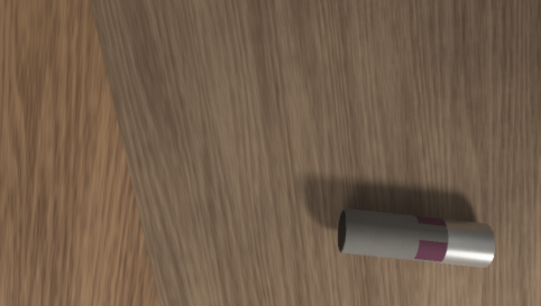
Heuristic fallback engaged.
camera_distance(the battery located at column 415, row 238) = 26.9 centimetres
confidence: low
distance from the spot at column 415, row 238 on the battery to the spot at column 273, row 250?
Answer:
7 centimetres
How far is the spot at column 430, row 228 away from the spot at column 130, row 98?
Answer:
15.1 centimetres
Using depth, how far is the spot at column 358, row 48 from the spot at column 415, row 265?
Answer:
11.5 centimetres
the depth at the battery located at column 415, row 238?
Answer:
24.5 centimetres
